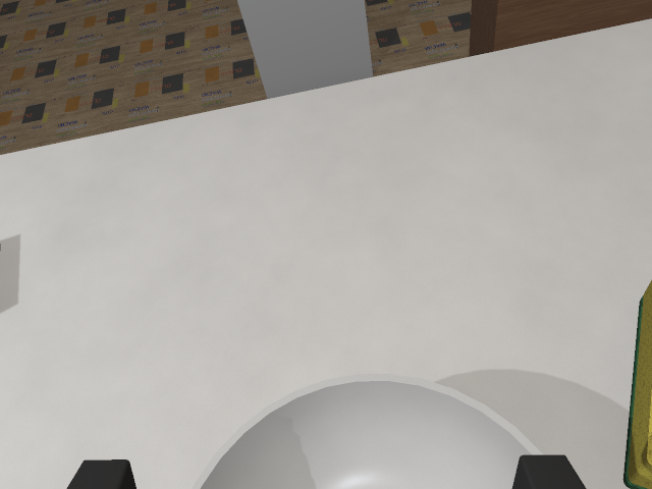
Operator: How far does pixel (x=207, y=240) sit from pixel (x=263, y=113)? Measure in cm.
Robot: 10.6 cm
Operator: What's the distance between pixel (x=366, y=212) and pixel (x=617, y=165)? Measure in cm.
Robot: 14.1 cm
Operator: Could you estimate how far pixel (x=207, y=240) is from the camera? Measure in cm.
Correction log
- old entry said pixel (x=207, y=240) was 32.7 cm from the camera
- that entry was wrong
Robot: 33.3 cm
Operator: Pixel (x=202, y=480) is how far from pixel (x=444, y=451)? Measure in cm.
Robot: 9.4 cm
